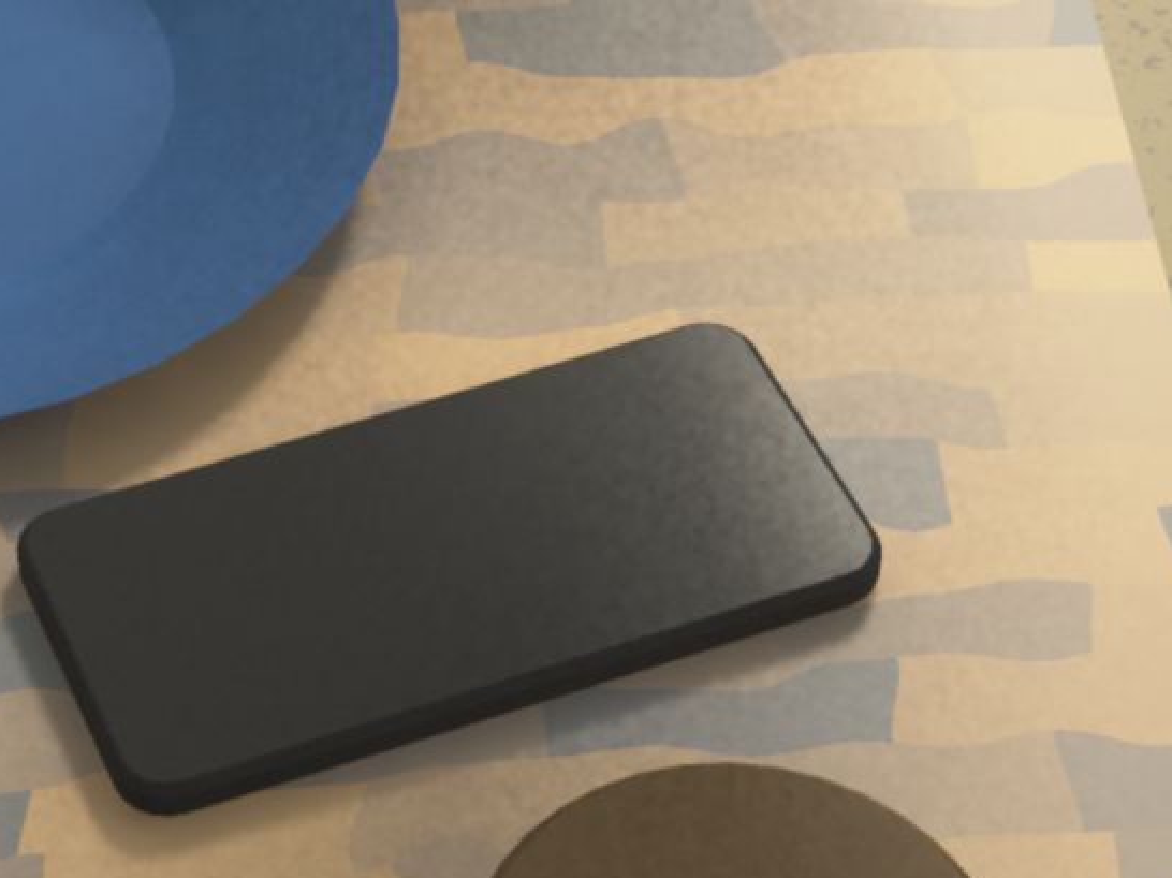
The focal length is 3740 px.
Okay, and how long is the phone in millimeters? Somewhere around 142 millimetres.
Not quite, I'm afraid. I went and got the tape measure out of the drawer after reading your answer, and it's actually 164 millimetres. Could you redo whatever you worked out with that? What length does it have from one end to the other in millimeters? Based on your figure, 164 millimetres.
